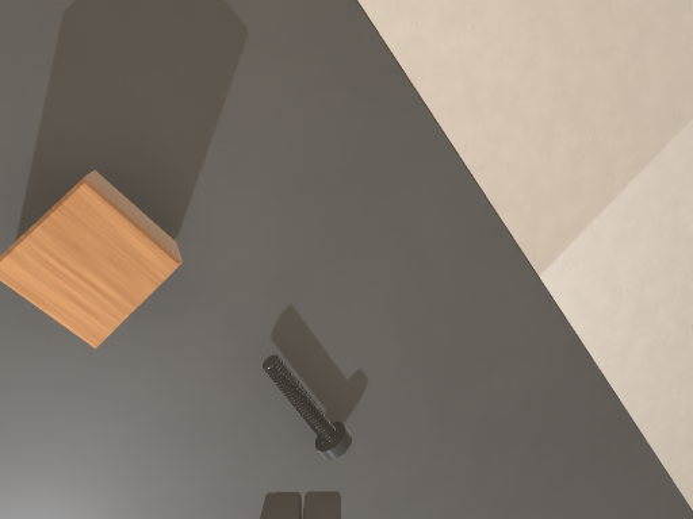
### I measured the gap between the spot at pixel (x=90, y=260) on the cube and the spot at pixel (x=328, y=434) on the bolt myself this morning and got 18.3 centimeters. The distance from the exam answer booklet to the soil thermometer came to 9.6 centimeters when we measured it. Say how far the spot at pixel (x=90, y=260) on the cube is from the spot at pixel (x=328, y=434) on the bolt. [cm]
18.3 centimeters.

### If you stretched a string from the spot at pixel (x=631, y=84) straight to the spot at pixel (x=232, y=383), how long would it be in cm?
163 centimeters.

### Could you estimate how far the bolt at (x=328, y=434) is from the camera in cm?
32.7 centimeters.

